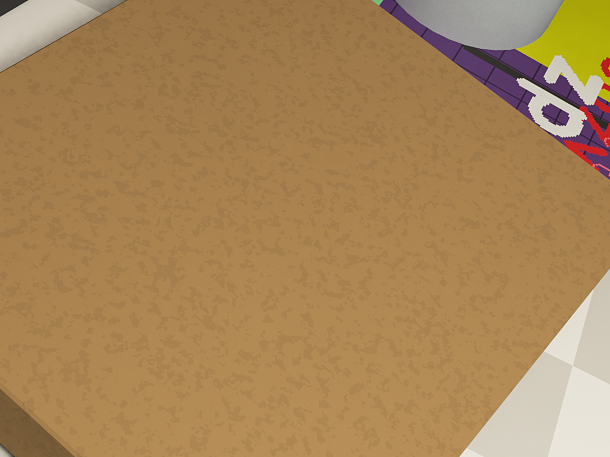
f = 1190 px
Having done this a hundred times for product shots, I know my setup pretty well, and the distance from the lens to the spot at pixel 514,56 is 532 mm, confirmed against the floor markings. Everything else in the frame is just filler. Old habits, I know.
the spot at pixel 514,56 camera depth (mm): 532
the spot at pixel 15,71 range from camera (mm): 401
